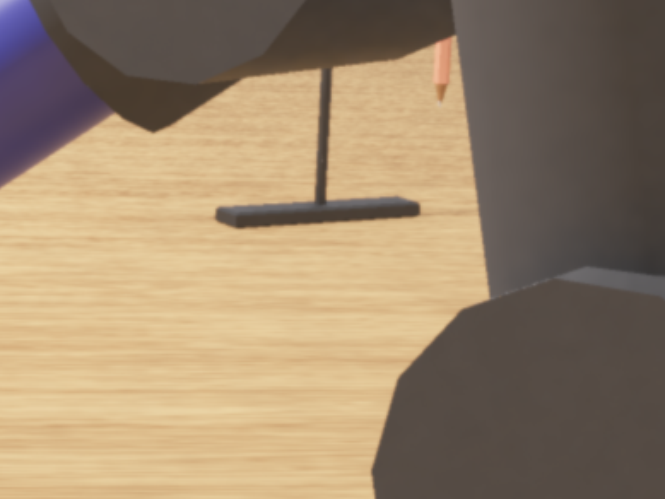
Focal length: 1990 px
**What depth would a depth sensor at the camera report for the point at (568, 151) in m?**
About 0.433 meters.

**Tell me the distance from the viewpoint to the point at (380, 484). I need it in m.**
About 0.45 meters.

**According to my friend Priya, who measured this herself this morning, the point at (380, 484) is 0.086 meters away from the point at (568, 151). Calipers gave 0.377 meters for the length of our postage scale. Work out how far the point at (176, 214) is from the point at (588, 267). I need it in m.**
About 1.042 meters.

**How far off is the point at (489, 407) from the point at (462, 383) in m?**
About 0.008 meters.

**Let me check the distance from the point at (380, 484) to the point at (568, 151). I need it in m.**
0.086 meters.

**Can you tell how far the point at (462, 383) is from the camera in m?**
About 0.436 meters.

